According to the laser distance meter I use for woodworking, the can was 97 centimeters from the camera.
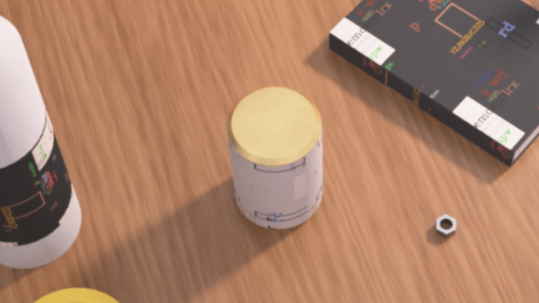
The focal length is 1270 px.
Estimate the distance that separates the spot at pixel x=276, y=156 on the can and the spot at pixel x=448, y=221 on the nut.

approximately 17.5 centimeters

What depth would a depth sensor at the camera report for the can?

97 centimeters

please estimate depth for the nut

approximately 105.5 centimeters

